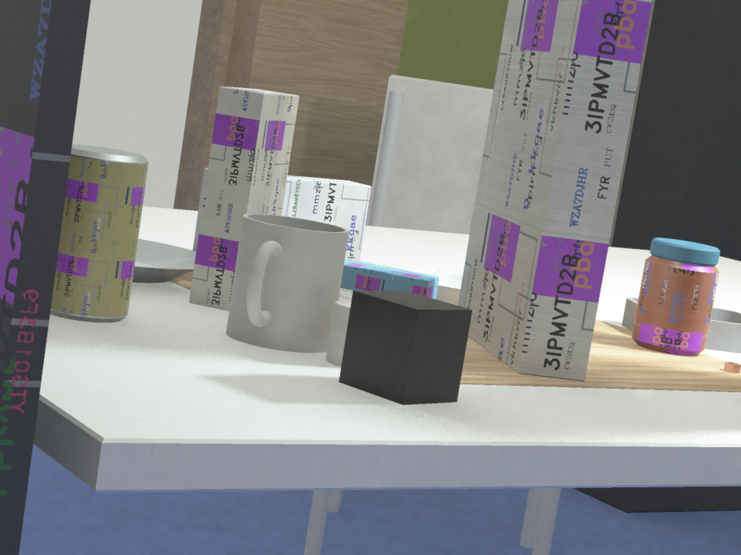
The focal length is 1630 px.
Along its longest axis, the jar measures 9.8 centimeters.
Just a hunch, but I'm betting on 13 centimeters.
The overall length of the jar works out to 9.8 centimeters.
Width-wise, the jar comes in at 6.3 centimeters.
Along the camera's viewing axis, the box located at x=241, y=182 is 130 centimeters out.
